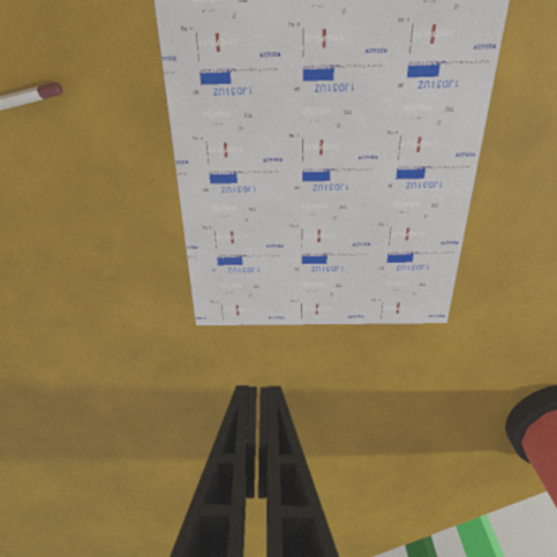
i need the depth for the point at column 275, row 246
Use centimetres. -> about 34.7 cm
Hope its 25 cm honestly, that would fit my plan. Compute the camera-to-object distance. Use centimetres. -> about 34.7 cm
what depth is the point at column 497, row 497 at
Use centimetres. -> about 48.9 cm
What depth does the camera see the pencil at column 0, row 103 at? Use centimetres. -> about 28.9 cm
